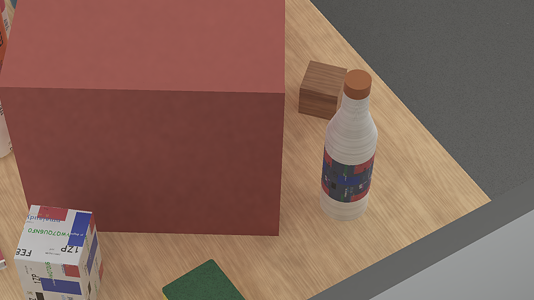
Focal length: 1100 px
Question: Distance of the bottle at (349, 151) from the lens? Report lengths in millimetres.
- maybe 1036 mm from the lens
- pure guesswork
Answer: 1260 mm

